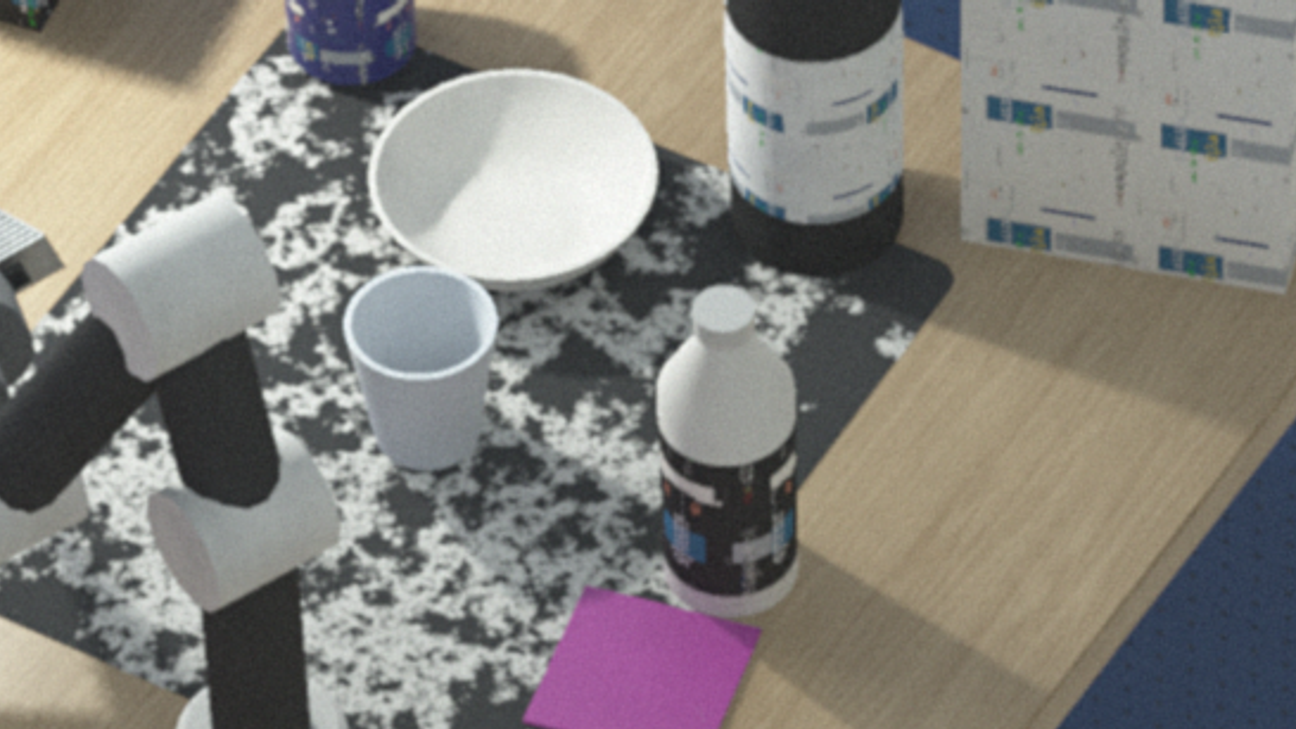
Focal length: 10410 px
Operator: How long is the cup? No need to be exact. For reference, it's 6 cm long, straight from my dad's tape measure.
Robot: 6 cm
